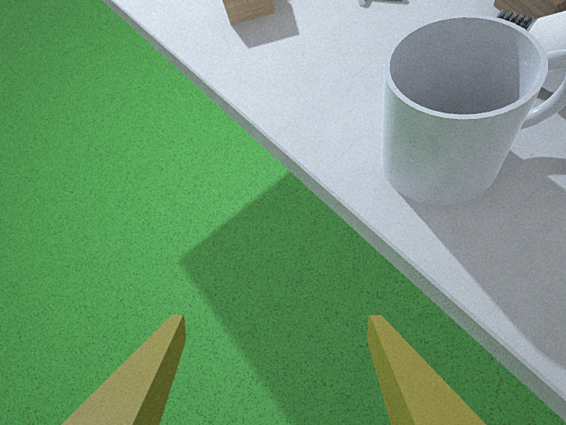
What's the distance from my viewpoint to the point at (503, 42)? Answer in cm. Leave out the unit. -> 21.6
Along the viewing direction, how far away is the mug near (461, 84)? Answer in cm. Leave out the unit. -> 25.6
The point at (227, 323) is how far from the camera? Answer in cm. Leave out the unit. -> 101.4
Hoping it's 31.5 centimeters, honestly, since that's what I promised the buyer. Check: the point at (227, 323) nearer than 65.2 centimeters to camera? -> No.
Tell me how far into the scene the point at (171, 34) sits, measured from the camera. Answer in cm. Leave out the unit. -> 41.4
